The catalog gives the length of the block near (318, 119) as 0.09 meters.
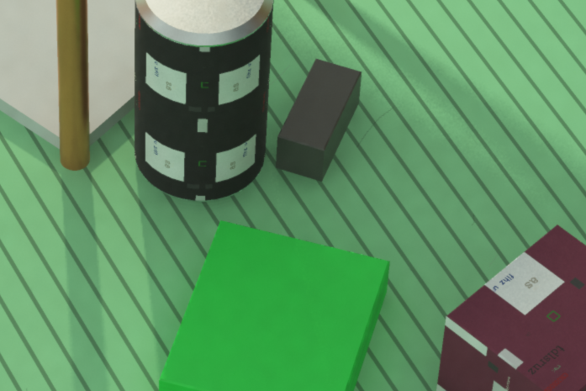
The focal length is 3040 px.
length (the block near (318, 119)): 0.09 meters.
